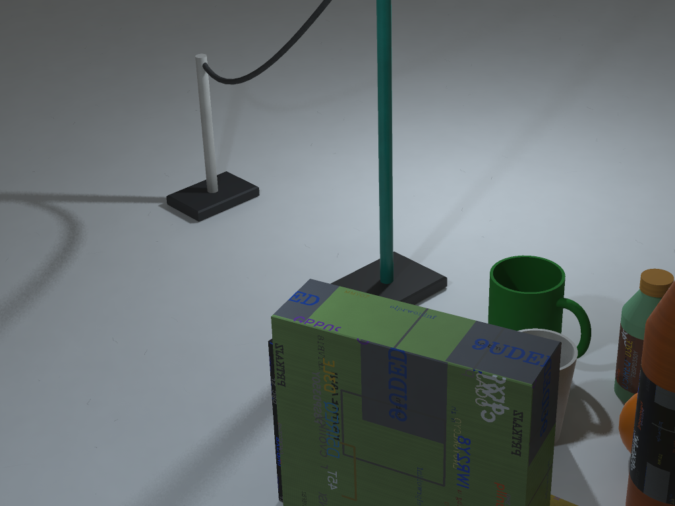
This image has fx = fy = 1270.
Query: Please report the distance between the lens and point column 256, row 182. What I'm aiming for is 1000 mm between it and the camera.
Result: Maybe 1650 mm.
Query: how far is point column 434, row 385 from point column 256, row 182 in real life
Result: They're about 861 mm apart.
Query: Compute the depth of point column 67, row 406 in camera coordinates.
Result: Its depth is about 1241 mm.
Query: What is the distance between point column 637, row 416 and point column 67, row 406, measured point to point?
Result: roughly 549 mm
